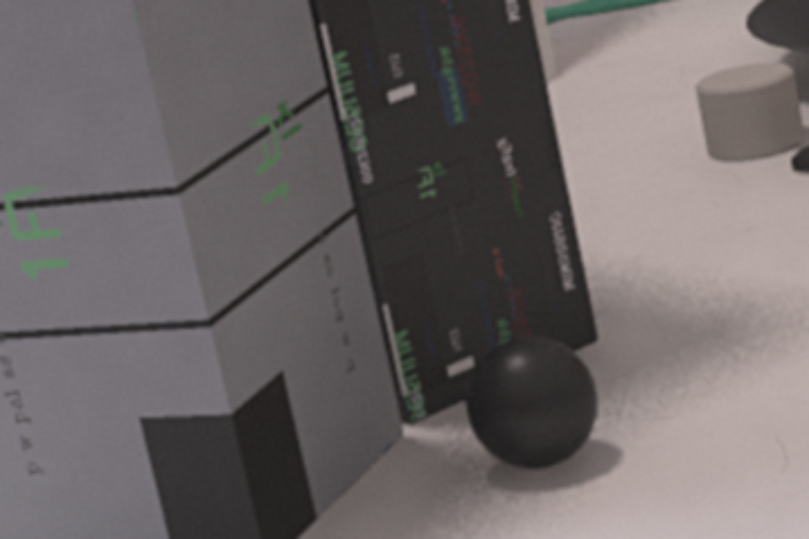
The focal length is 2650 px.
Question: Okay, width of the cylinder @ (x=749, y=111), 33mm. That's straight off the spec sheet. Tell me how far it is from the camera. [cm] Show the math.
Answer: Real size = 3.3 cm (your figure)
Edge pixels: (701, 121), (799, 103)
Apparent size = √((799 - 701)² + (121 - 103)²) = 100 px
Distance = focal length × real size / apparent size = 2650 × 3.3 / 100 = 87.5 cm
